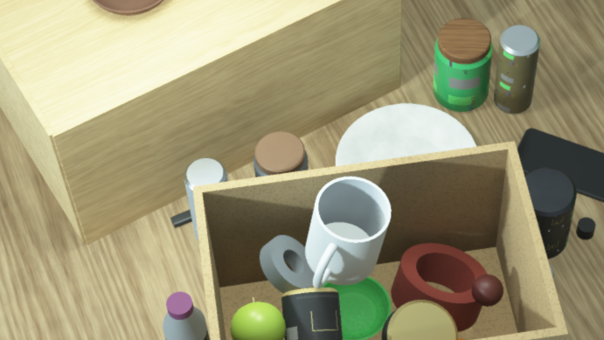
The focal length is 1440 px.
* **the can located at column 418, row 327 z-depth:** 1.64 m.
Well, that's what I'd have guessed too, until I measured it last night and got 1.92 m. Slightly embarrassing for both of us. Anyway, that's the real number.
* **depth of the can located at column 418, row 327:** 1.92 m.
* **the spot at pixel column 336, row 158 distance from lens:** 2.24 m.
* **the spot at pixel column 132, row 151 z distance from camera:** 2.09 m.
